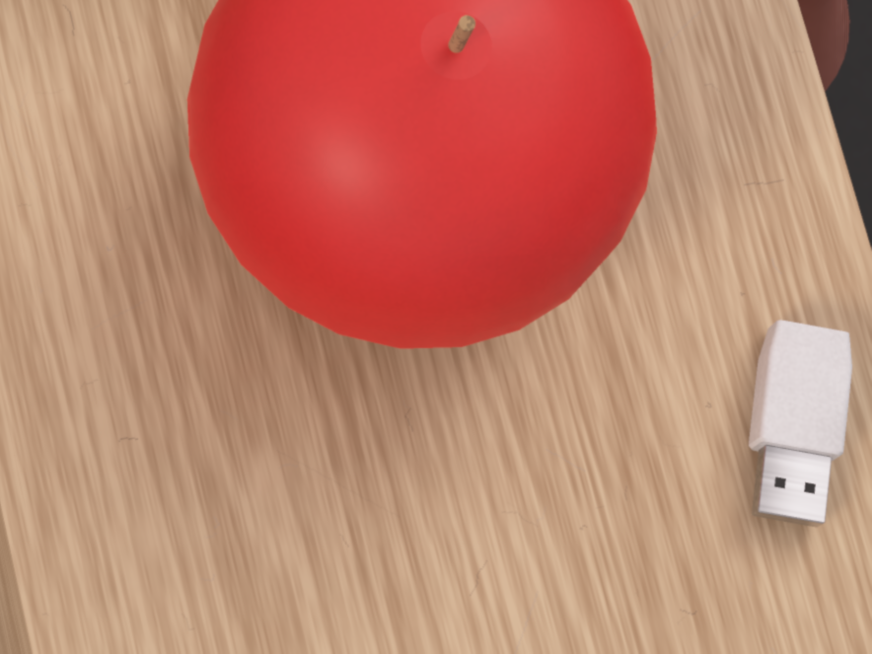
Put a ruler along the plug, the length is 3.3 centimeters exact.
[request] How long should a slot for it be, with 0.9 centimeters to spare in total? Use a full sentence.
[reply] It works out to 4.2 centimeters.
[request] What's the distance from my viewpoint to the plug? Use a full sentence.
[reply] The plug has a depth from the camera of 46.2 centimeters.
